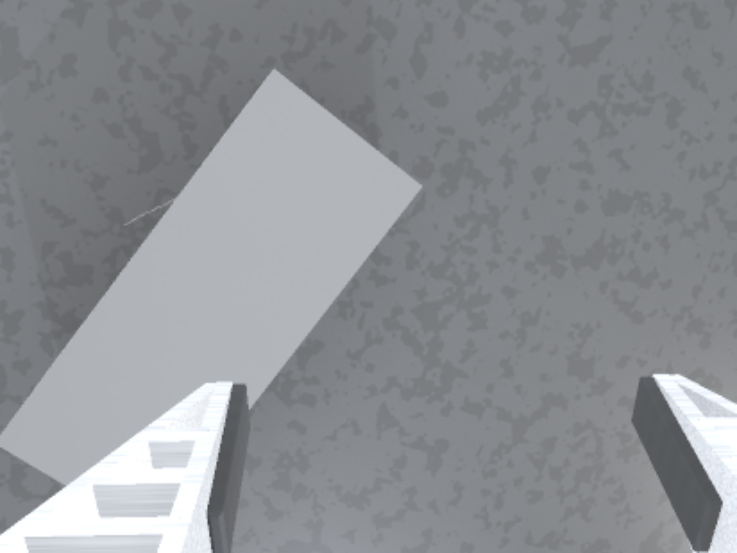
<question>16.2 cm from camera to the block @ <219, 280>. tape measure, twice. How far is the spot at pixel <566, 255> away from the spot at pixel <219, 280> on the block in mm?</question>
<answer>Straight line: 114 mm.</answer>
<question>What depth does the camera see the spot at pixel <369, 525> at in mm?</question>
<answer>That's 243 mm.</answer>
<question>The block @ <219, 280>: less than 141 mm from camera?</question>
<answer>No</answer>
